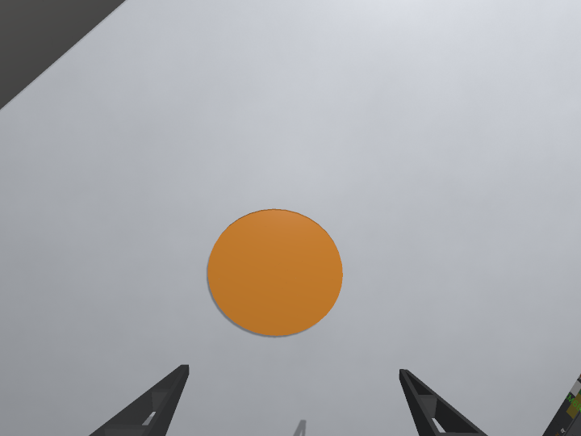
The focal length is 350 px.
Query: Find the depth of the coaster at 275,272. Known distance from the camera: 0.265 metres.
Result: 0.265 metres.
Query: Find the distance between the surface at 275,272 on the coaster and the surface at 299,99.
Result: 0.124 metres.
